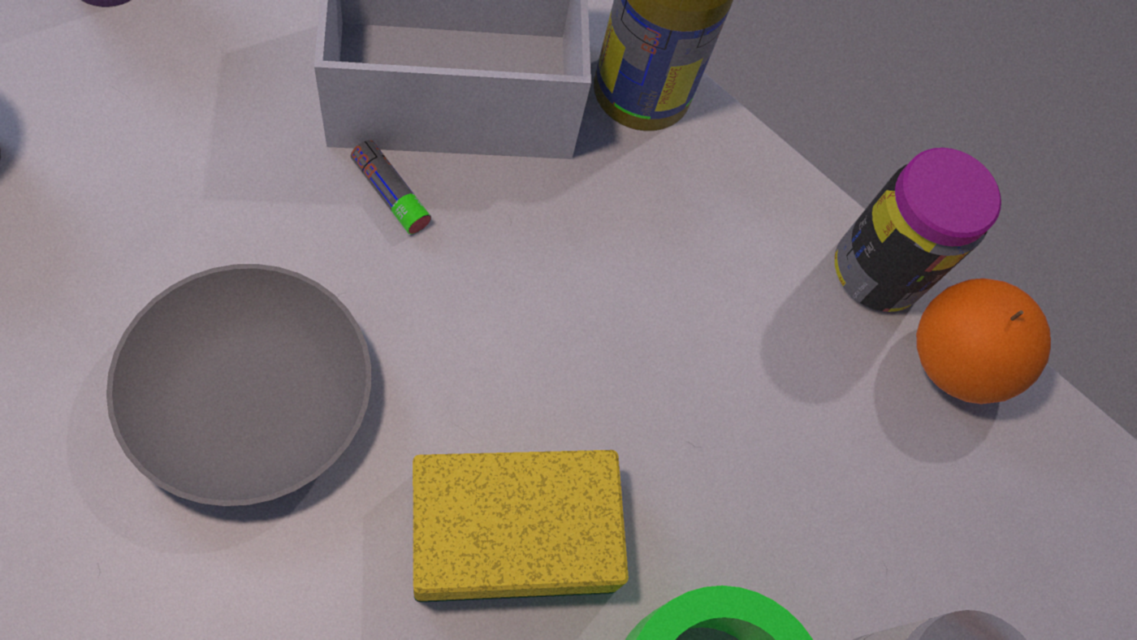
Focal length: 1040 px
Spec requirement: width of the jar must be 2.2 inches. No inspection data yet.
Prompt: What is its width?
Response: 2.4 inches

